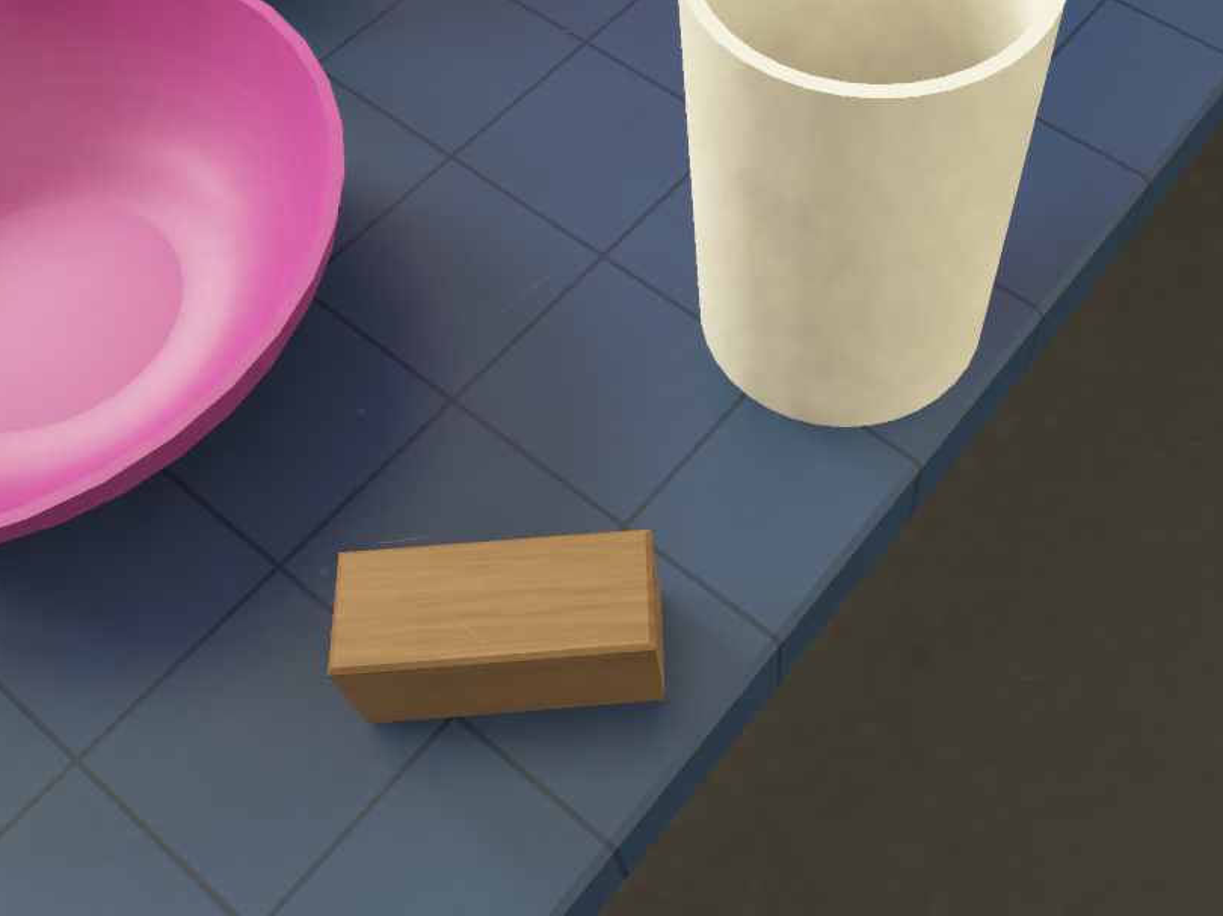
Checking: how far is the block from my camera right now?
25 centimeters
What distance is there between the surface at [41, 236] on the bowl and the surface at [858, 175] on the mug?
22.1 centimeters
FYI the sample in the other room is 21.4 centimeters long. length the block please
6.1 centimeters
